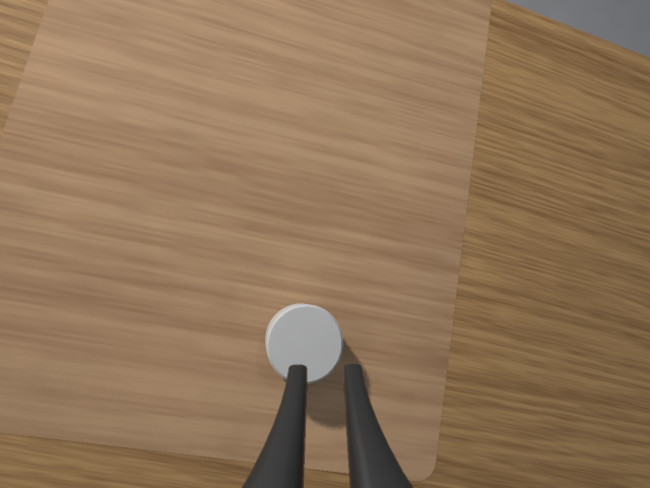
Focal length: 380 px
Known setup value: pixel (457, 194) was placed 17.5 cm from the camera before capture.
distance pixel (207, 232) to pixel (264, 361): 5.6 cm
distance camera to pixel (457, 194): 17.5 cm
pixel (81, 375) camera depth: 13.7 cm
